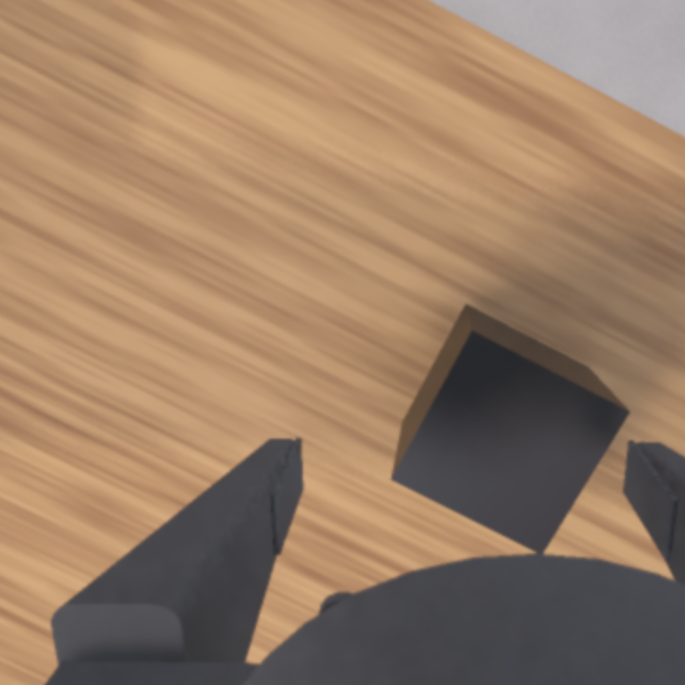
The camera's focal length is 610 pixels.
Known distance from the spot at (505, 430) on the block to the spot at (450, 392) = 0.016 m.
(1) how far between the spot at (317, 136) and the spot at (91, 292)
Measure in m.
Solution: 0.085 metres
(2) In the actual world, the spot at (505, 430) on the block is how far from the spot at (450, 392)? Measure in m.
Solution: 0.016 metres
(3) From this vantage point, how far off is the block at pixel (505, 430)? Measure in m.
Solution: 0.142 metres
